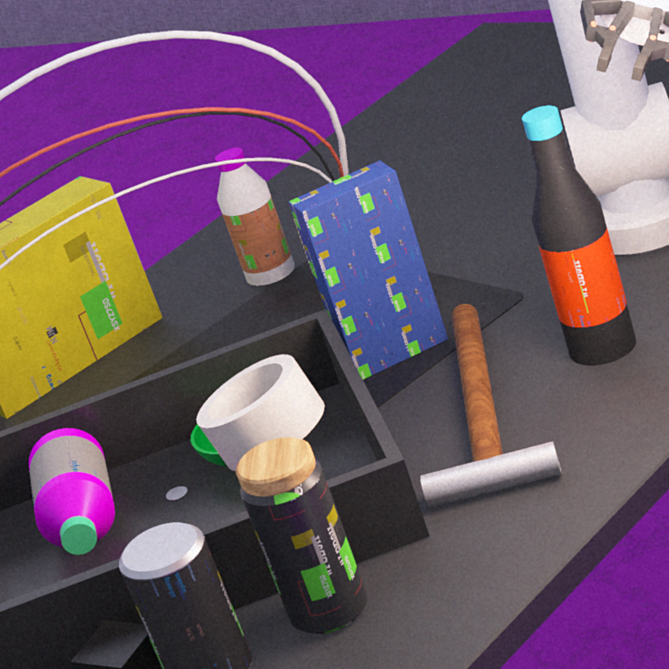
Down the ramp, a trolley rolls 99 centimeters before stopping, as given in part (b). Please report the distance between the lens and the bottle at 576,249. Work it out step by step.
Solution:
True span: about 6.0 cm
Opposite edges: (538, 244), (606, 226)
Span in pixels = sqrt((606 - 538)^2 + (244 - 226)^2) = 70 px
Focal length: about 1830 px
Depth = focal length * true span / span in pixels = 1830 * 6.0 / 70 = 156.9 cm
